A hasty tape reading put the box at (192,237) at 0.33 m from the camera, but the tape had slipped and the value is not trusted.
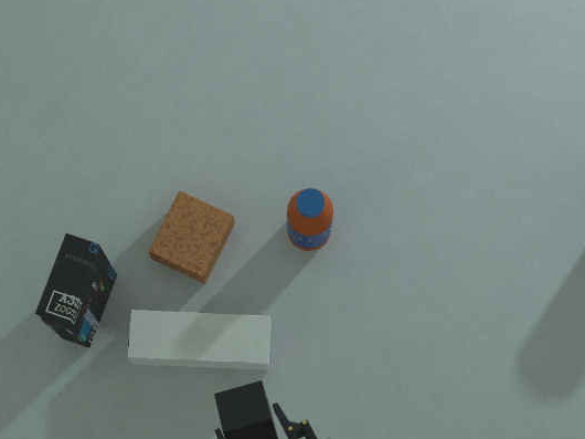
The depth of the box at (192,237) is 1.65 m.
